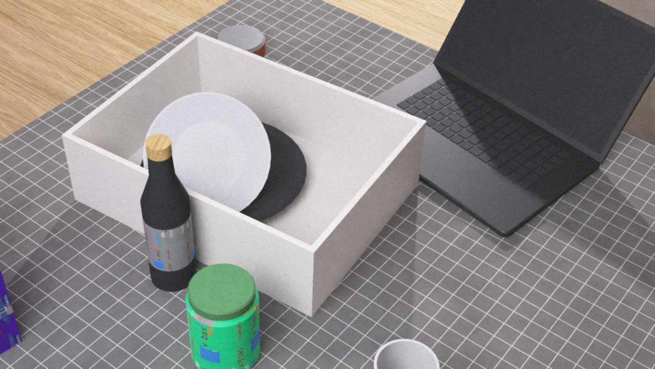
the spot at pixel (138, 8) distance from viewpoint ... 113.1 inches
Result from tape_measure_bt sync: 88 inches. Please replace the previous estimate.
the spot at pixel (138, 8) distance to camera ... 88 inches
